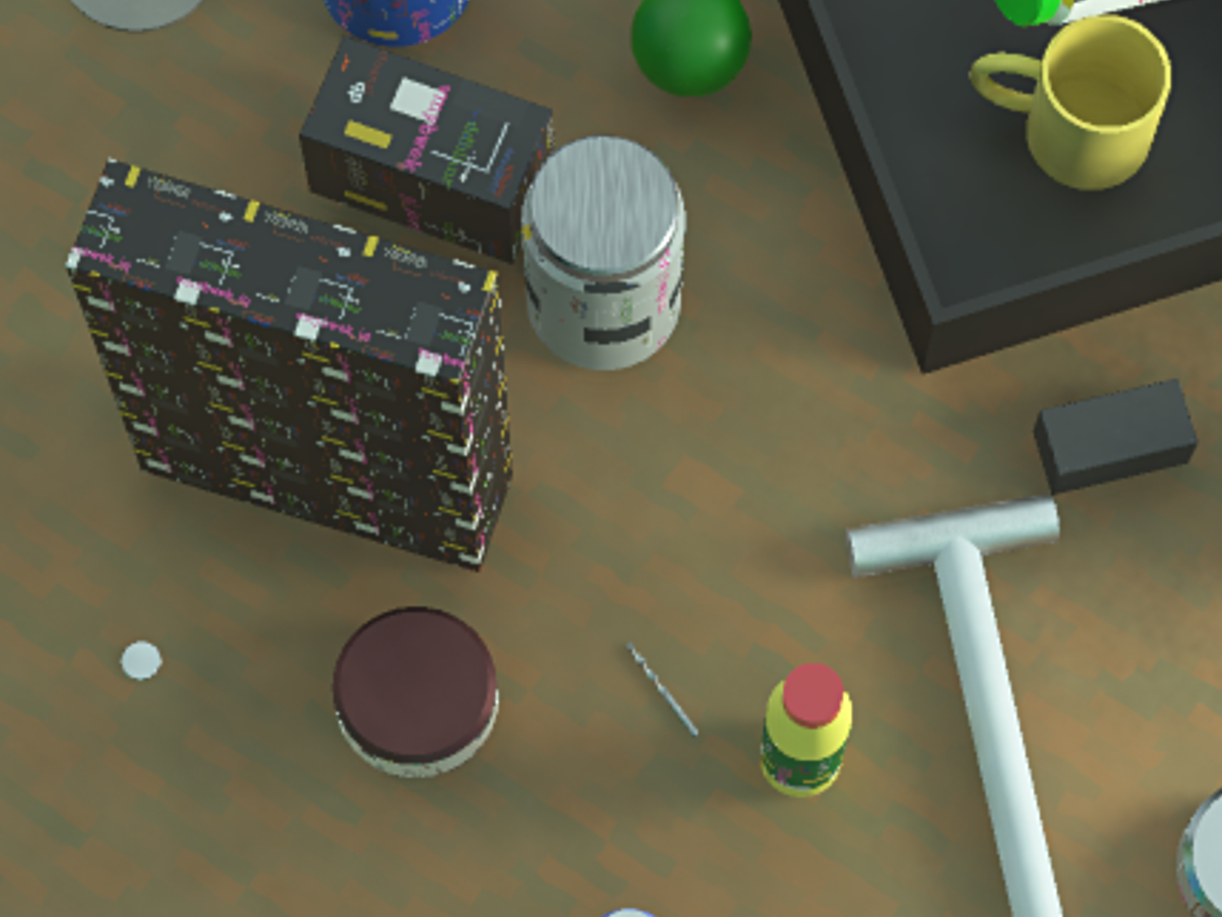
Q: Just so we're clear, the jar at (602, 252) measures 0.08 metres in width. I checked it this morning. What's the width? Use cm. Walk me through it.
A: True size = 8.0 cm (as stated)
No estimate is needed, so the answer is 8.0 cm.
